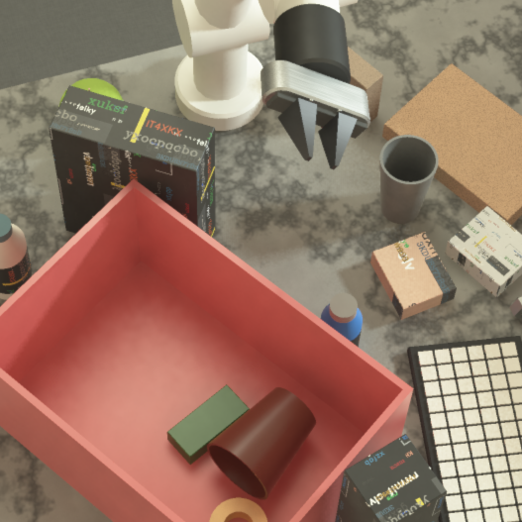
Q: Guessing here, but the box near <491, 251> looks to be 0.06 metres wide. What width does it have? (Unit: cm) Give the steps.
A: Depth ≈ 184.9 cm
Endpoints: (464, 227), (519, 274)
Apparent size = √((519 − 464)² + (274 − 227)²) = 72 px
Focal length ≈ 1590 px
True size = depth × apparent size / focal length = 184.9 × 72 / 1590 = 8.4 cm
